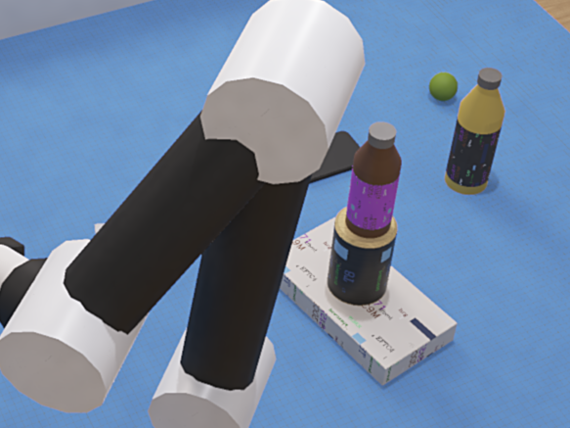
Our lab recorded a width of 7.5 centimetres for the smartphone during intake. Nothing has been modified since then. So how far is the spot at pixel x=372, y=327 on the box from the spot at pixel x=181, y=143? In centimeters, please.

approx. 59.5 centimetres

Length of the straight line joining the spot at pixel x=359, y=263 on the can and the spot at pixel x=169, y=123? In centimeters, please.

approx. 45.3 centimetres

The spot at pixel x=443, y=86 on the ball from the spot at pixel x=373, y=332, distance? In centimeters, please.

approx. 48.7 centimetres

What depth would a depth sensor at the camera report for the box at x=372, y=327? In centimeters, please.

approx. 148.2 centimetres

